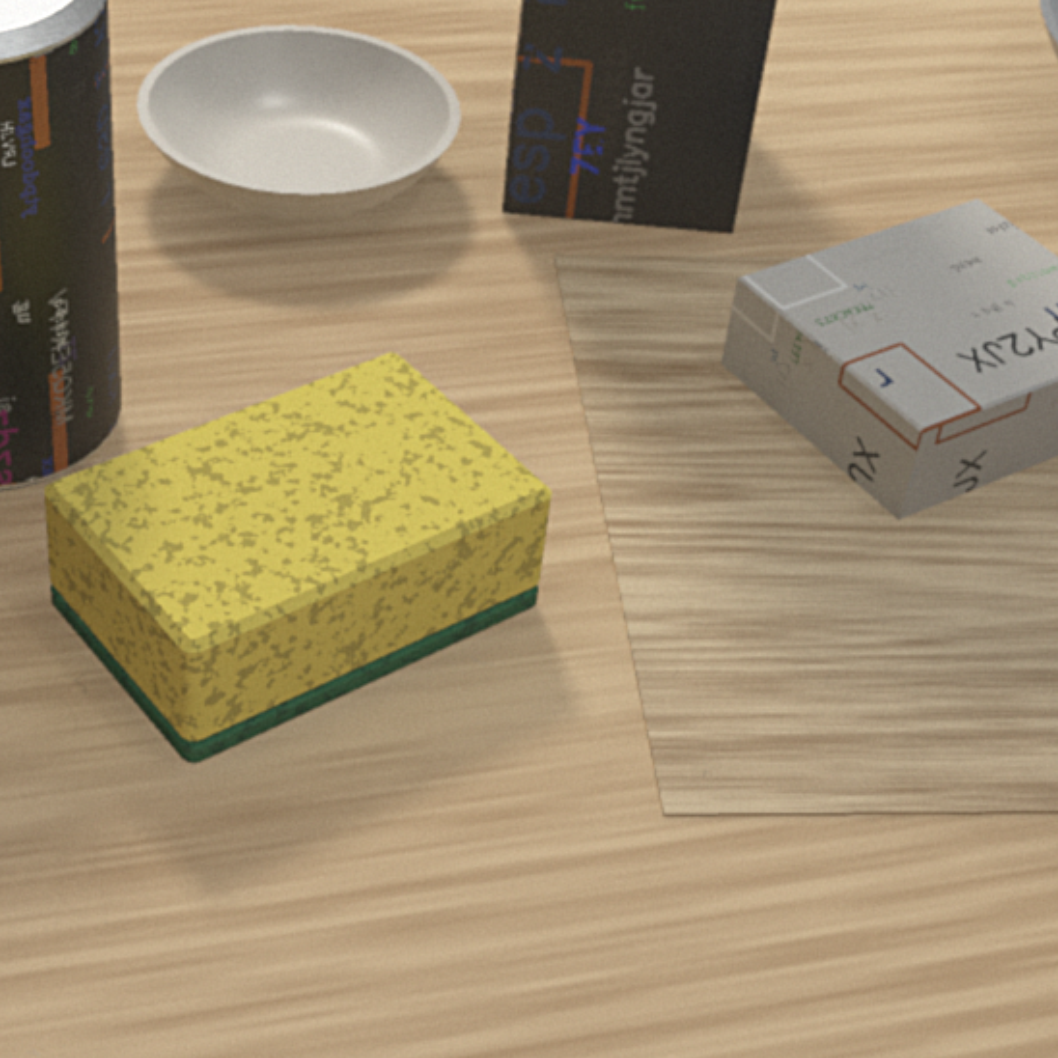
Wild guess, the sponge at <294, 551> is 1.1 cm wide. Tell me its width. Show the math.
Depth ~ 49.5 cm
Endpoints: (239, 412), (365, 684)
Size in pixels = sqrt((365 - 239)**2 + (684 - 412)**2) = 300 px
Focal length ~ 2210 px
Real size = depth * size in pixels / focal length = 49.5 * 300 / 2210 = 6.7 cm
